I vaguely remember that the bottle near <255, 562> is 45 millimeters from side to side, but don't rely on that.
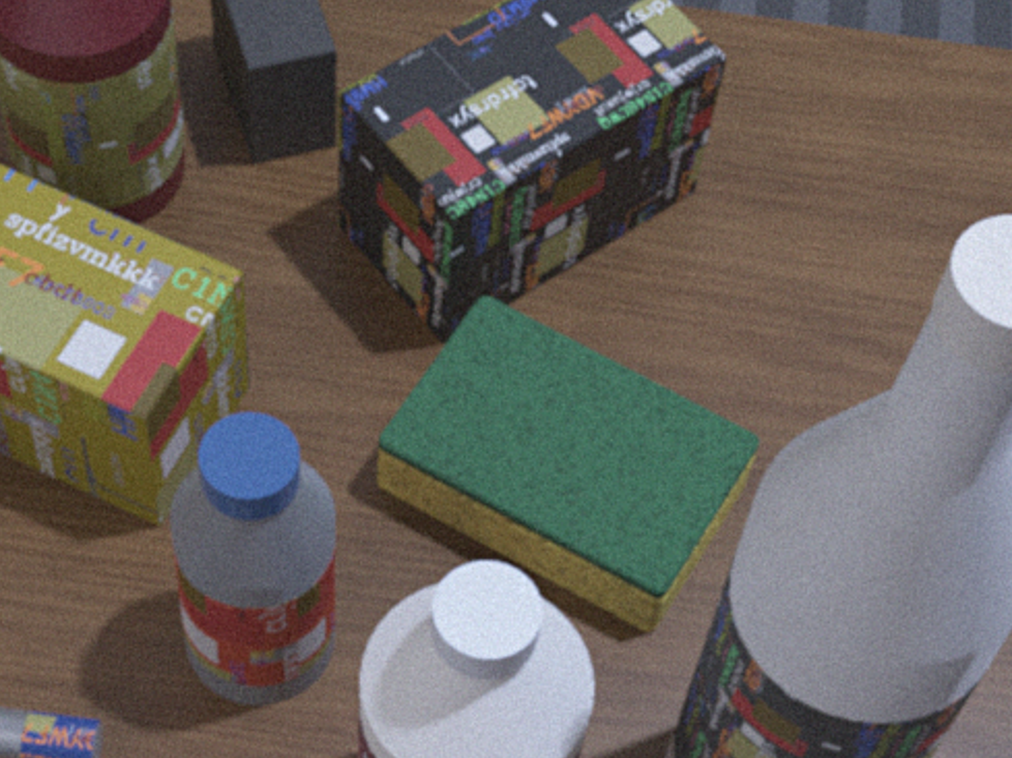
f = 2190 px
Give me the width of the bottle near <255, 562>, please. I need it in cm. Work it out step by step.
Depth ≈ 67.8 cm
Endpoints: (174, 558), (334, 558)
Size in pixels = 334 - 174 = 160 px
Physical size = depth · size in pixels / focal length = 67.8 · 160 / 2190 = 5.0 cm
